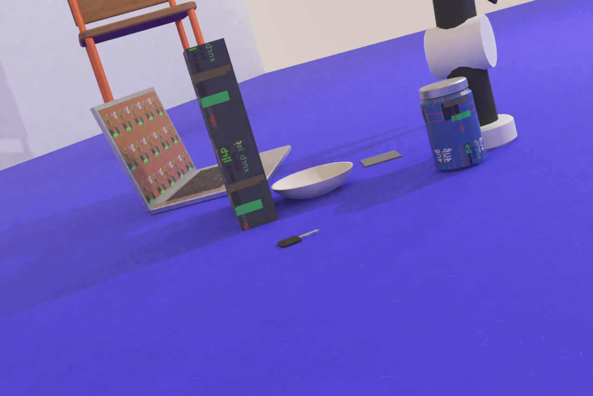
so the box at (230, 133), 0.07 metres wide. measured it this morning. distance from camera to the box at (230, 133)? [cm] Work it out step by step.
Physical size ≈ 7.0 cm (given)
Opposite edges: (210, 140), (251, 128)
Size in the image = √((251 − 210)² + (140 − 128)²) = 43 px
Focal length ≈ 730 px
Depth = focal length × physical size ÷ size in the image = 730 × 7.0 ÷ 43 = 118.8 cm
